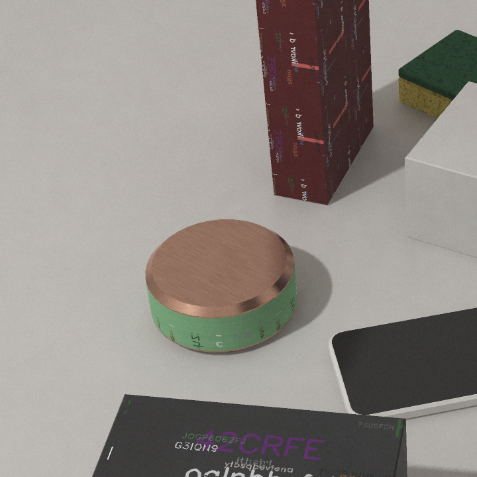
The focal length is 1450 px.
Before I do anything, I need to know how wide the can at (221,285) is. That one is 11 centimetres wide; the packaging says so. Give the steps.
True size = 11.0 cm (from the question)
No estimate is needed, so the answer is 11.0 cm.
